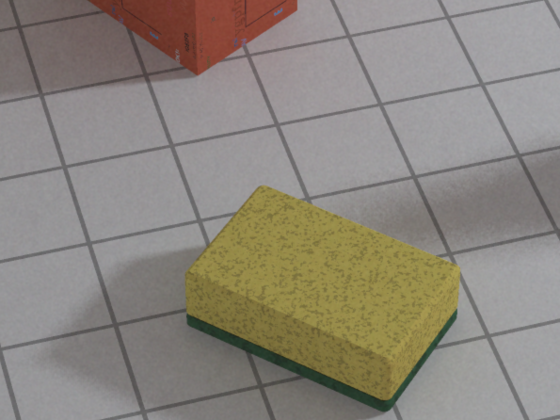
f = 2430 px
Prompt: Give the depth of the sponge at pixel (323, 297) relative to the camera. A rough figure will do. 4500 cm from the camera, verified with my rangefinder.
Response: 4500 cm can't be right. It looks like about 95 cm.

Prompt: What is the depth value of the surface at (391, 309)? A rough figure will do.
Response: Close to 94 cm.

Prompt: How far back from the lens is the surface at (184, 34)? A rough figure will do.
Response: Roughly 107 cm from the viewpoint.

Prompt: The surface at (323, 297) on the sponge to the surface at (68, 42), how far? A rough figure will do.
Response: About 22 cm apart.

